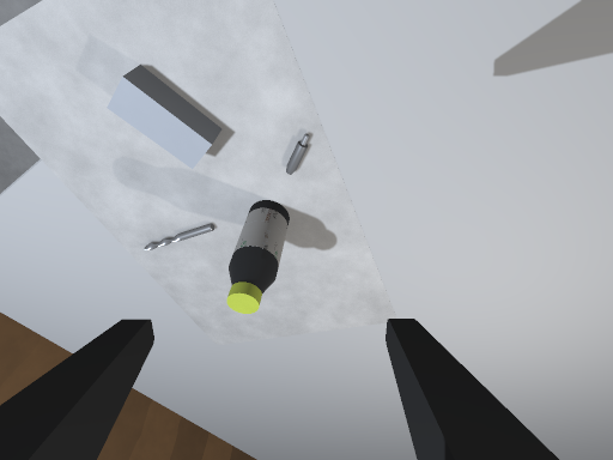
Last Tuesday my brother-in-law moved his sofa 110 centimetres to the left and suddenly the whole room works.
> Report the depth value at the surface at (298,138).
Maybe 35.6 centimetres.
